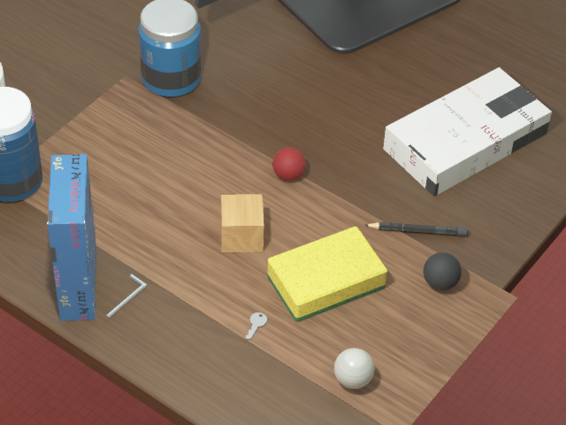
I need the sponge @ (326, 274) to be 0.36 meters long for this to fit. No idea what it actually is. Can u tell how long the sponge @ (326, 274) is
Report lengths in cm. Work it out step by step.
Distance from the camera ~ 170.8 cm
Edge pixels: (277, 292), (376, 254)
Apparent size = sqrt((376 - 277)**2 + (292 - 254)**2) = 106 px
Focal length ~ 1530 px
Real size = distance from the camera * apparent size / focal length = 170.8 * 106 / 1530 = 11.8 cm
